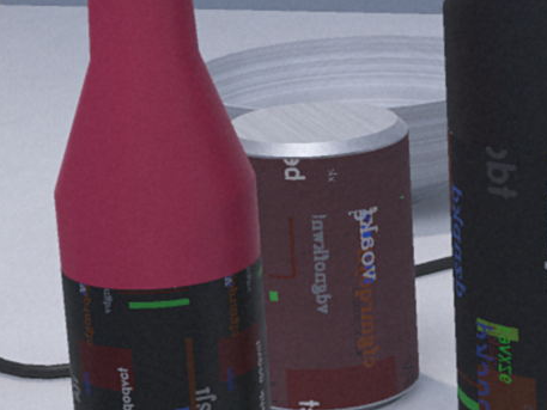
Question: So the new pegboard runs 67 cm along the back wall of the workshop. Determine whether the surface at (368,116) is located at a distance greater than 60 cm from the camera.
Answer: Yes

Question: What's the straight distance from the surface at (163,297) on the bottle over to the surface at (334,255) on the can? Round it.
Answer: About 19 cm

